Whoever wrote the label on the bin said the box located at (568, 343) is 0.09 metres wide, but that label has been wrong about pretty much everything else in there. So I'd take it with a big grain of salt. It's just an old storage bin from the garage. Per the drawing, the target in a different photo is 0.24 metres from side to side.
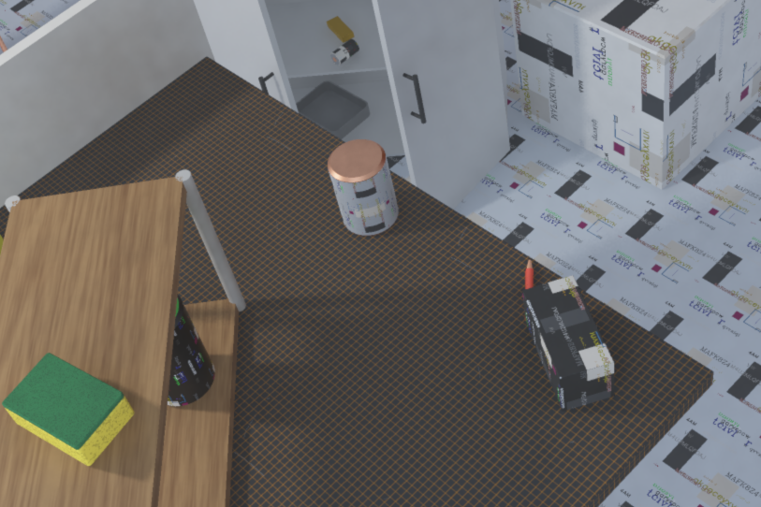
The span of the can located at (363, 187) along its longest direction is 0.12 metres.
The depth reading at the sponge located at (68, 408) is 1.07 metres.
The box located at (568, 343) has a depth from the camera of 1.27 metres.
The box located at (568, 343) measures 0.07 metres across.
